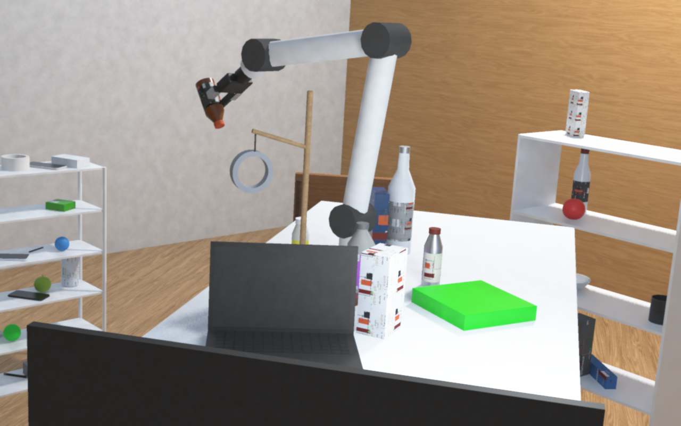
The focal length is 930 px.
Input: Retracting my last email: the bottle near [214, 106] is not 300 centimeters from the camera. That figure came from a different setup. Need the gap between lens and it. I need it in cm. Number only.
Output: 269
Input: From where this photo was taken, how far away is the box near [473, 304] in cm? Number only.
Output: 209
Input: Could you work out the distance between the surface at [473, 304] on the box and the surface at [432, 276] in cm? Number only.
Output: 24
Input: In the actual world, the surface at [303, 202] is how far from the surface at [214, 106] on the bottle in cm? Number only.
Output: 58
